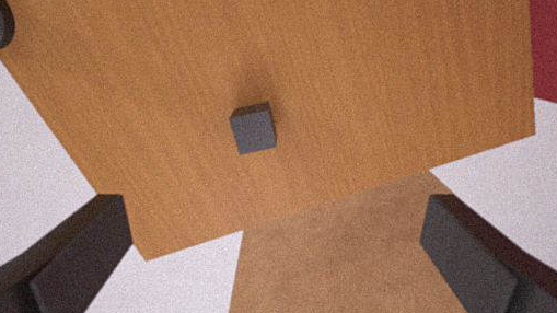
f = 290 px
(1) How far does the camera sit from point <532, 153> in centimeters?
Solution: 125.3 centimetres, roughly.
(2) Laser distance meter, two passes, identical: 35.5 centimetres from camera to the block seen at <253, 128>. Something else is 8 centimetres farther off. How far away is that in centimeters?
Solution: Going by the figure you gave, it's 43.5 centimetres.
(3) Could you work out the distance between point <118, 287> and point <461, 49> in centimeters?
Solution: Straight line: 169.7 centimetres.
